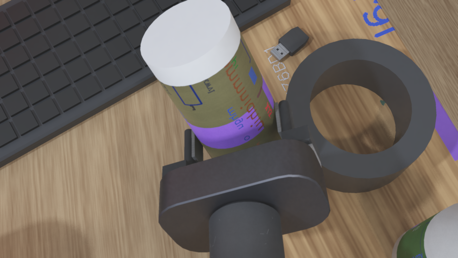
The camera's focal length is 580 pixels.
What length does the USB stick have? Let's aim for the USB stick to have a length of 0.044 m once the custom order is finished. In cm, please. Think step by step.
Distance from the camera ~ 49.8 cm
Opposite edges: (274, 57), (303, 32)
Size in pixels = sqrt((303 - 274)**2 + (57 - 32)**2) = 38 px
Physical size = distance from the camera * size in pixels / focal length = 49.8 * 38 / 580 = 3.3 cm
